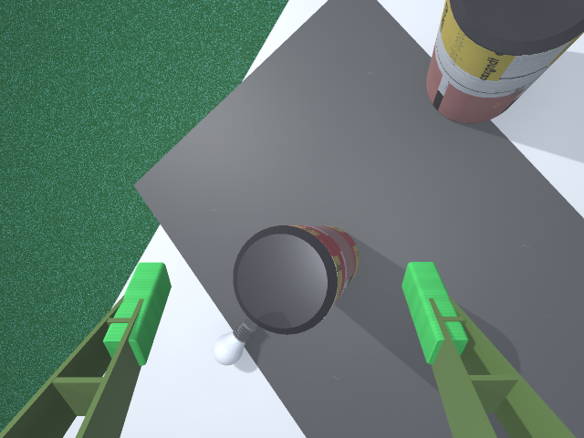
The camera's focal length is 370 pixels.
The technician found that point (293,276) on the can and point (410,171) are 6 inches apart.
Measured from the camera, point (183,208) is 12.6 inches away.
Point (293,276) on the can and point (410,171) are 6 inches apart.
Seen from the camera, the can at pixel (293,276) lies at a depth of 6.4 inches.
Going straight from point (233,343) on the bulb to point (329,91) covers 8.3 inches.
